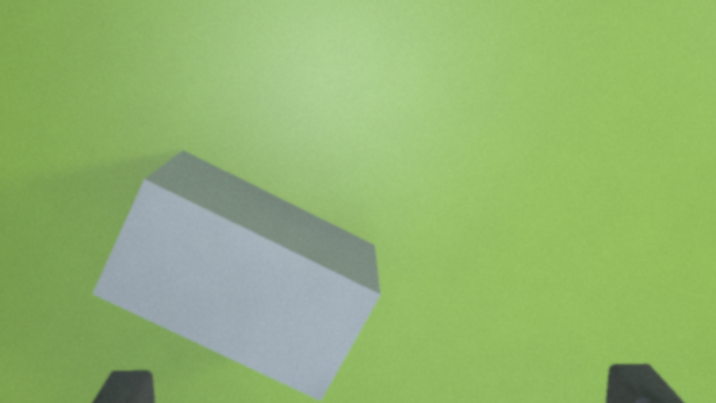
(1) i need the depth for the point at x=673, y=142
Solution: 22.1 centimeters
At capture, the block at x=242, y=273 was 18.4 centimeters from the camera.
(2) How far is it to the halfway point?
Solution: 9.2 centimeters
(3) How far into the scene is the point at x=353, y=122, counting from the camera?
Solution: 21.8 centimeters
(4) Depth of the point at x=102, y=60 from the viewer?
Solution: 21.2 centimeters
